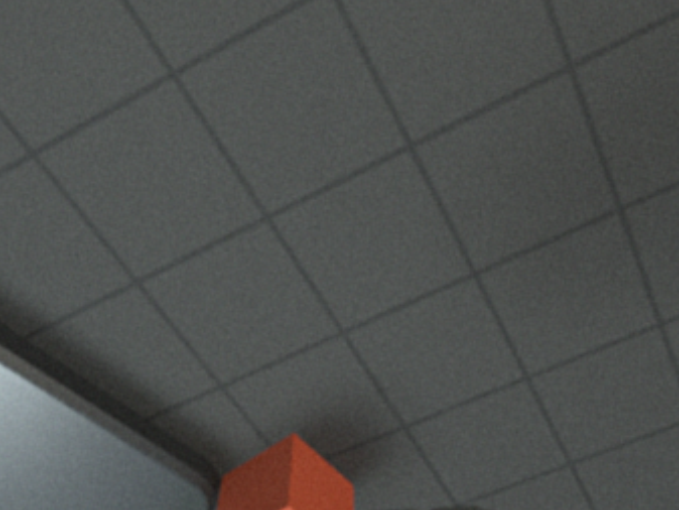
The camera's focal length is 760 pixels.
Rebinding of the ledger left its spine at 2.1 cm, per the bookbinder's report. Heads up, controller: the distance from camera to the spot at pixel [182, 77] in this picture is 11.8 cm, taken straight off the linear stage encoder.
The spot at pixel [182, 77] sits 11.8 cm from the camera.
